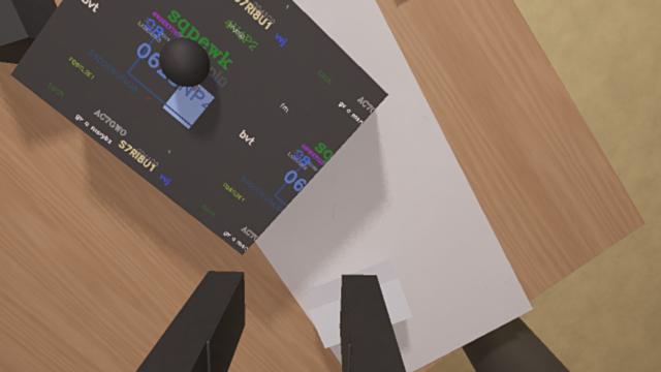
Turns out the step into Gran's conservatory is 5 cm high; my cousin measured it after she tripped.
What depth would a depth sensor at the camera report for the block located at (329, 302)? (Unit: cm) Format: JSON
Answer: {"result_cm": 31.5}
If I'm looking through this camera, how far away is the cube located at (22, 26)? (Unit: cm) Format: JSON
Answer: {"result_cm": 24.4}
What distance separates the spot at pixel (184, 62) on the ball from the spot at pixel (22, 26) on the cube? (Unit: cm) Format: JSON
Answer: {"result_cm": 13.6}
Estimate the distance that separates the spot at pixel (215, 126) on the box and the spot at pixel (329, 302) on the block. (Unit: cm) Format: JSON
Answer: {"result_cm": 17.9}
